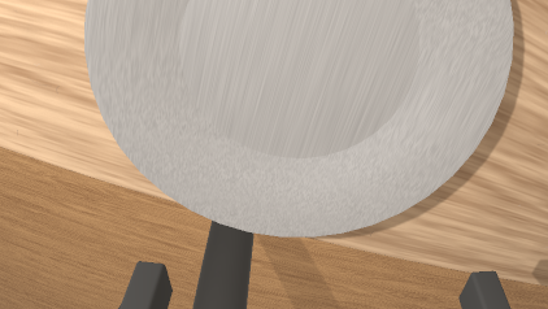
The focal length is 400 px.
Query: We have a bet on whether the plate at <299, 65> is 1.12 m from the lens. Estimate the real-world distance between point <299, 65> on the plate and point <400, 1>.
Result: My estimate is 0.064 m.
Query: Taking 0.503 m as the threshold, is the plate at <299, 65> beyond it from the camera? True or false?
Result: False.
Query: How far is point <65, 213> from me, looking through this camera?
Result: Close to 1.113 m.
